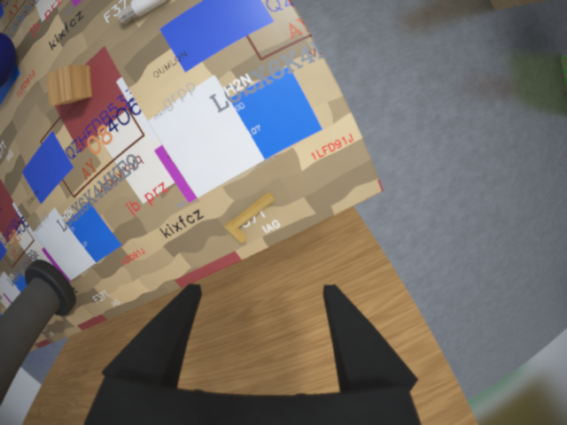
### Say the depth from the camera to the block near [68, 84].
About 6.1 in

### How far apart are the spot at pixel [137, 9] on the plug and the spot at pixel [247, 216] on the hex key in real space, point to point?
About 8.1 in

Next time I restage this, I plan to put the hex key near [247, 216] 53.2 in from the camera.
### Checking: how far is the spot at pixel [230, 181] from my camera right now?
About 9.1 in

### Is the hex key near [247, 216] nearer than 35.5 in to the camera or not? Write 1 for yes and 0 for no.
1

